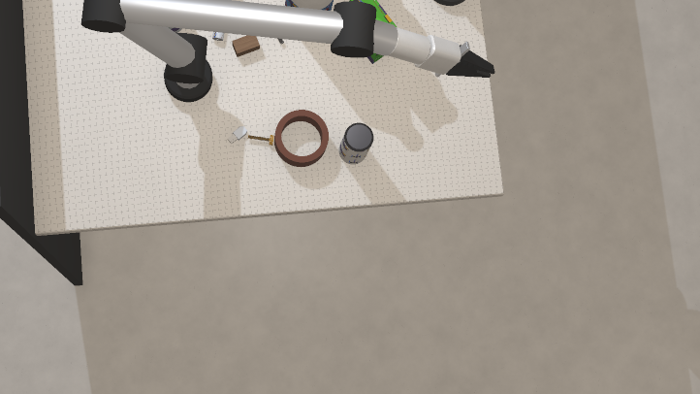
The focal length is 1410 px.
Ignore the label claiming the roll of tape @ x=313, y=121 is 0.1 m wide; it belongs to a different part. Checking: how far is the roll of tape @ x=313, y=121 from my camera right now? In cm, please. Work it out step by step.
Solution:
True span ≈ 9.8 cm
Edge pixels: (274, 138), (328, 138)
Apparent span = 328 - 274 = 54 px
Distance from the camera = focal length * true span / apparent span = 1410 * 9.8 / 54 = 255.9 cm
